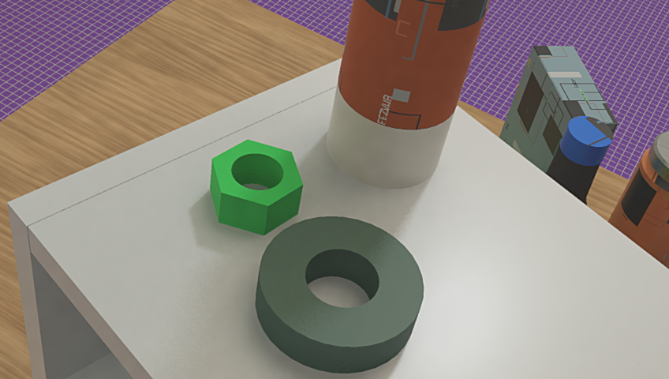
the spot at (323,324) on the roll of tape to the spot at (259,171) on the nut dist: 100 millimetres
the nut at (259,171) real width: 43 millimetres
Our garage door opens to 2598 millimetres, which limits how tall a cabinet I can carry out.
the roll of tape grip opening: 69 millimetres
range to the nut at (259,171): 445 millimetres
